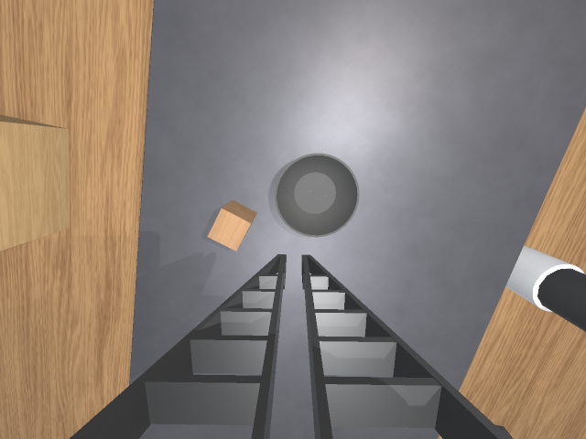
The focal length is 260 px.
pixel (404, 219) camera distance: 43.2 centimetres
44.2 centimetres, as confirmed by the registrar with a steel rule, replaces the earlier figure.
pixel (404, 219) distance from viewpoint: 44.2 centimetres
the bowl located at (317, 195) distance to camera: 42.7 centimetres
